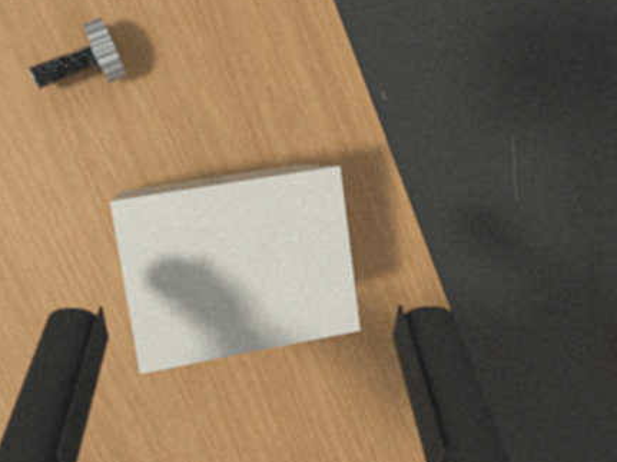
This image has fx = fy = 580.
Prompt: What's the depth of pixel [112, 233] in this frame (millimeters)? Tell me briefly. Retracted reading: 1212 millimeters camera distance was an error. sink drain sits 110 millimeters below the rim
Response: Somewhere near 193 millimeters.

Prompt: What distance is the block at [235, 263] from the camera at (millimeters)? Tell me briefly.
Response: Approximately 156 millimeters.

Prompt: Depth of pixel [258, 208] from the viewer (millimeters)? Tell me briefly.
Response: 156 millimeters from the camera.

